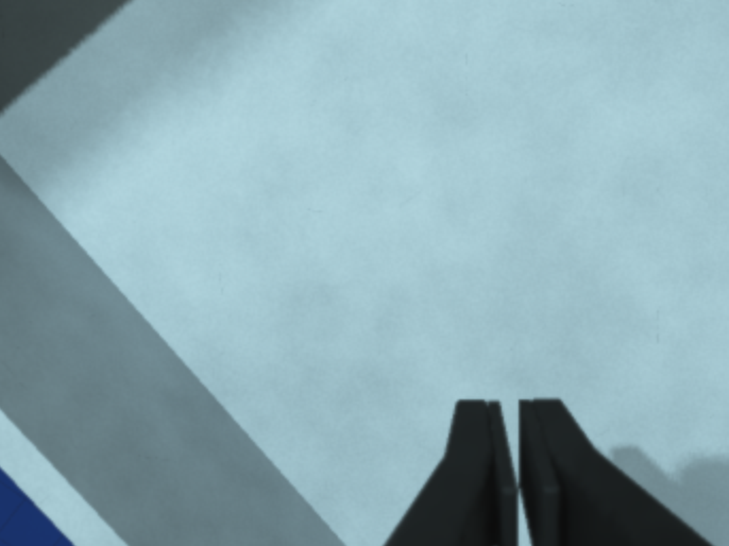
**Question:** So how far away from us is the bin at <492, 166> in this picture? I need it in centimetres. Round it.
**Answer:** 18 cm

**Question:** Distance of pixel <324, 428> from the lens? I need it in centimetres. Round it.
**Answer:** 19 cm

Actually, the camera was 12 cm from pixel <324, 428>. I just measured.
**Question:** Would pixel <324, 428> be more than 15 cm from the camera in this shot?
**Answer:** No

